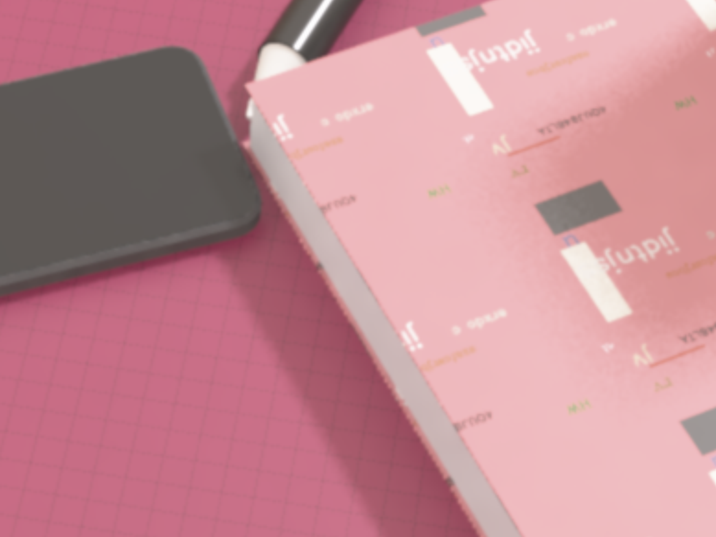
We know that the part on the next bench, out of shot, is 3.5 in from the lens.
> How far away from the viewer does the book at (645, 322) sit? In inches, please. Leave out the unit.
33.2
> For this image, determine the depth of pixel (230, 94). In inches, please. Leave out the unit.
36.2
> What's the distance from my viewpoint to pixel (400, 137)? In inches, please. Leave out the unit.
34.6
